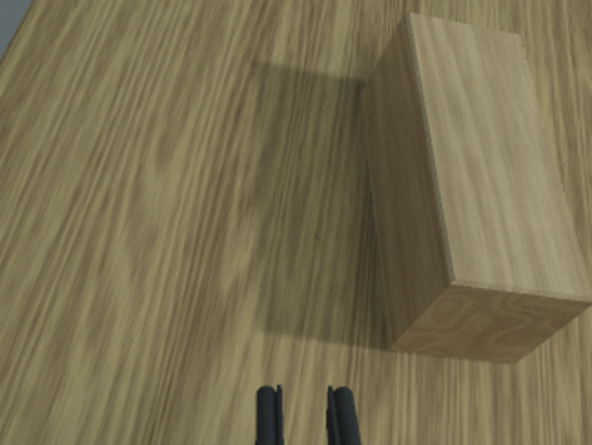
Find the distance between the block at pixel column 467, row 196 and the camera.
About 256 millimetres

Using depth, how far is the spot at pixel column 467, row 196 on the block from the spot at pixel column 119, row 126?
About 129 millimetres

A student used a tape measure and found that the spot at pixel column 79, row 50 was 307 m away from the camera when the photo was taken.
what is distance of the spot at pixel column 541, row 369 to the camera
About 289 millimetres

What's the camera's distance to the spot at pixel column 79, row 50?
Roughly 307 millimetres. The 307 m figure must have the wrong number or unit.

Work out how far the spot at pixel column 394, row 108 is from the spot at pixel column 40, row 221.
About 134 millimetres

